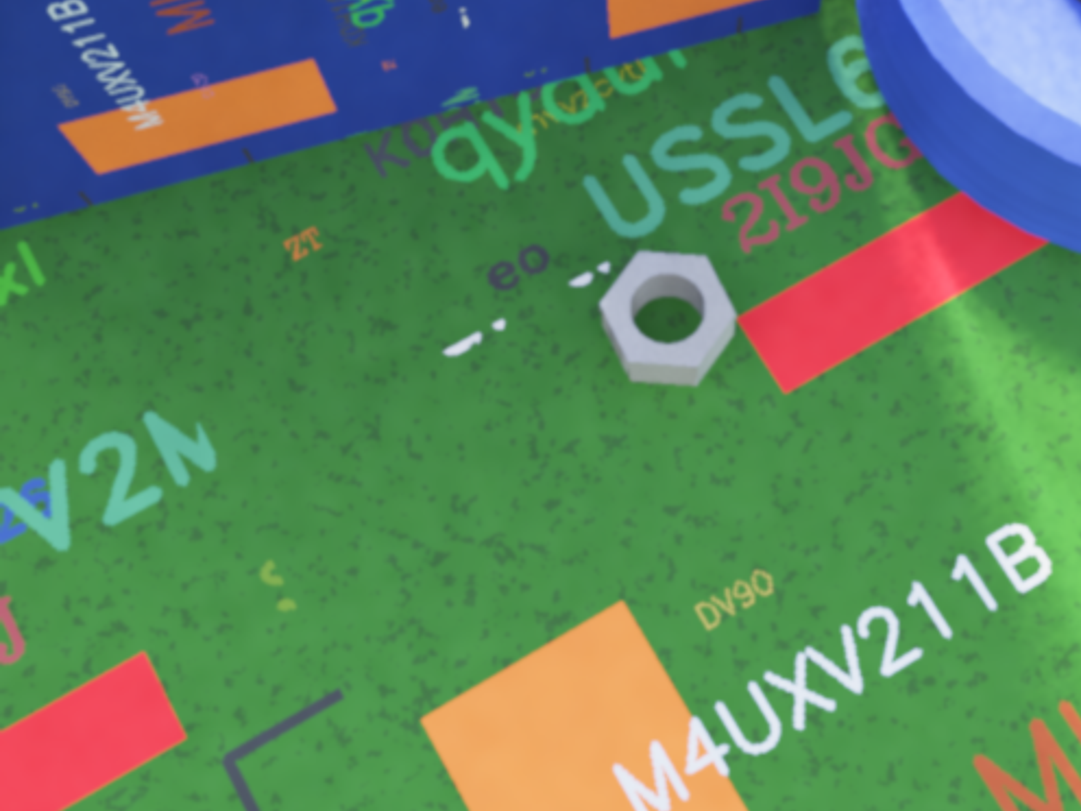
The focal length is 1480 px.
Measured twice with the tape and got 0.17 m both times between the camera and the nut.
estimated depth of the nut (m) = 0.17
